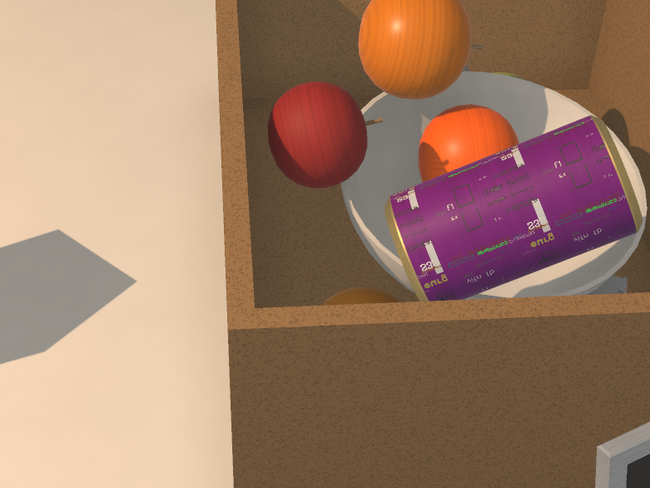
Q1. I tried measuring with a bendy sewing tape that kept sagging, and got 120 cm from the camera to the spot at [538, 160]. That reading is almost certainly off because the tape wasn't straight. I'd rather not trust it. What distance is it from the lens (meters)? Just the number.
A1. 0.651

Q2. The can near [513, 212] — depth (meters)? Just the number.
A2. 0.647

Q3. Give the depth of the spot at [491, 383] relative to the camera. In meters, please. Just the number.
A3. 0.629

